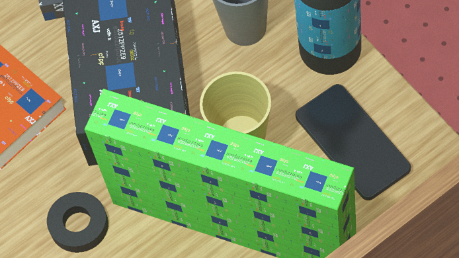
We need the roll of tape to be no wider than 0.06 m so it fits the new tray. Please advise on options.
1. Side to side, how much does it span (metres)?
0.07 m
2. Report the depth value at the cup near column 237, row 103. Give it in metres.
1.85 m
